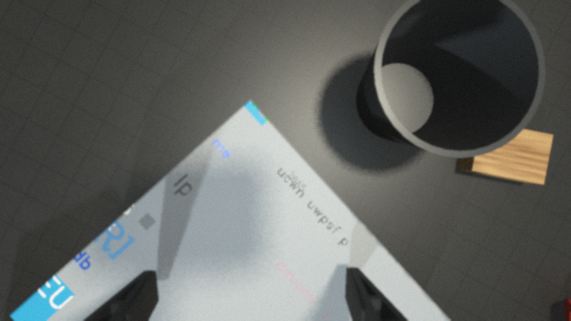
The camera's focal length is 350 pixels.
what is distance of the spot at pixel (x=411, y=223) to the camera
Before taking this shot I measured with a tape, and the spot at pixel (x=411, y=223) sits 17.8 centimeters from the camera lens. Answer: 17.8 centimeters
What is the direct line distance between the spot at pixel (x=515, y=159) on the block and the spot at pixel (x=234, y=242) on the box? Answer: 13.9 centimeters
